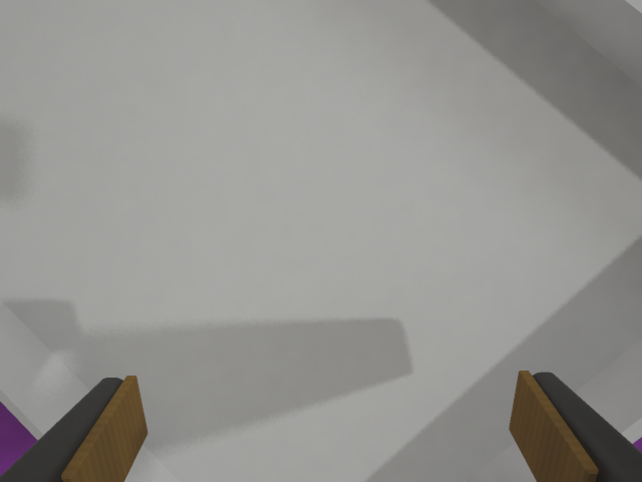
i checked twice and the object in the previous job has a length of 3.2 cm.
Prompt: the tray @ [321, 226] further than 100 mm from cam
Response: yes

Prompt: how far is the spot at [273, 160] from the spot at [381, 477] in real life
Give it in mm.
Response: 105 mm or so.

